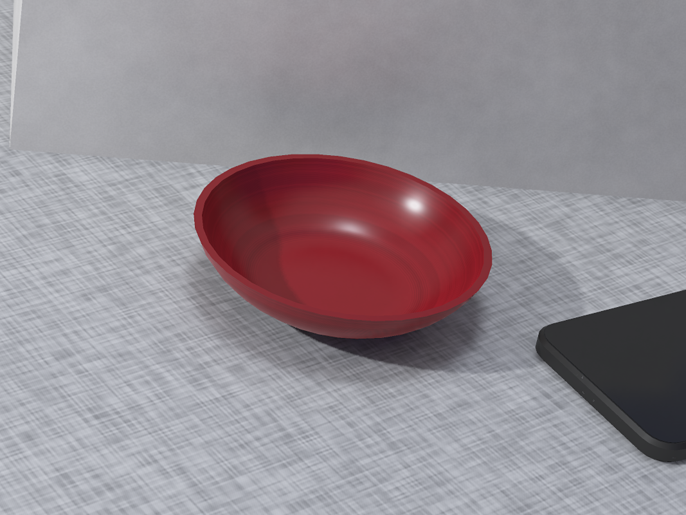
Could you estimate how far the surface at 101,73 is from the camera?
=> 77.3 cm
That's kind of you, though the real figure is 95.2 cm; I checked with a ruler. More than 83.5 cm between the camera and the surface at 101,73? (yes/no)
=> yes
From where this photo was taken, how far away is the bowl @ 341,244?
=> 93.7 cm
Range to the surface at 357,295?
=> 90.4 cm
